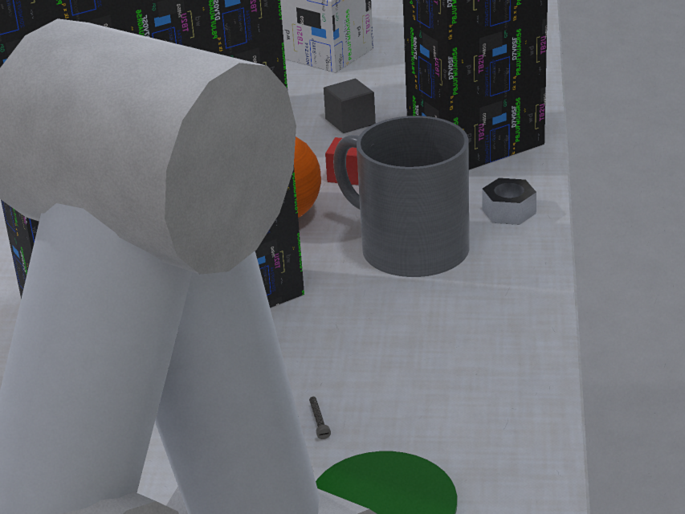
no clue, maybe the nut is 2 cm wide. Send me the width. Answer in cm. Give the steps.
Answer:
Distance ≈ 120.3 cm
Edges: (482, 201), (536, 201)
Apparent size = 536 − 482 = 54 px
Focal length ≈ 1490 px
Real size = distance × apparent size / focal length = 120.3 × 54 / 1490 = 4.4 cm
